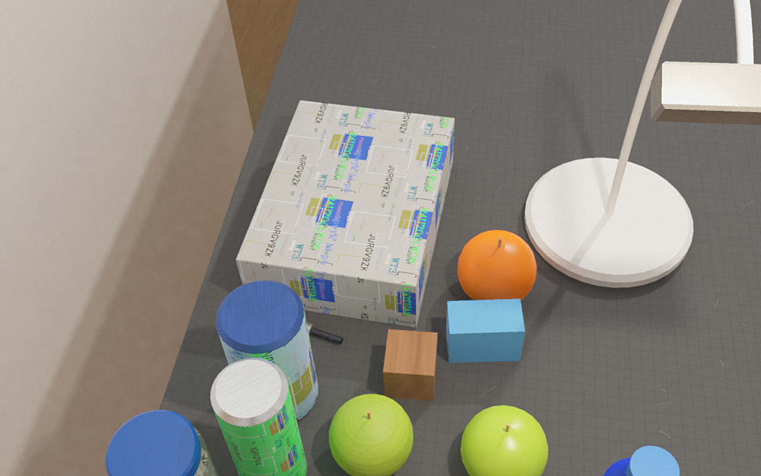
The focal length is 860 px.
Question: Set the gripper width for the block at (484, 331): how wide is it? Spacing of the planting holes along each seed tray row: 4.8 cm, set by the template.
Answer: 6.5 cm

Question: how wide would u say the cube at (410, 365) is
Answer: 4.2 cm

